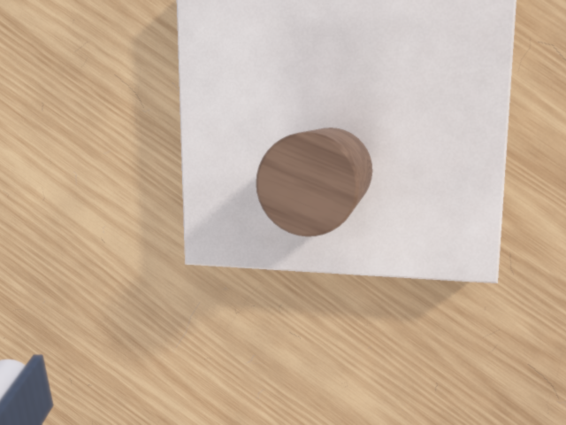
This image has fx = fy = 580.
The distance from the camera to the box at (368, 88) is 20 centimetres.
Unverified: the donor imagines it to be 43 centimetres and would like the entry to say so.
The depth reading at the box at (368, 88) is 20 centimetres.
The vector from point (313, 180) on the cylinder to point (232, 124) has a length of 6 centimetres.
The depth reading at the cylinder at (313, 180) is 17 centimetres.
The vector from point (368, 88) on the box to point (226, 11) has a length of 6 centimetres.
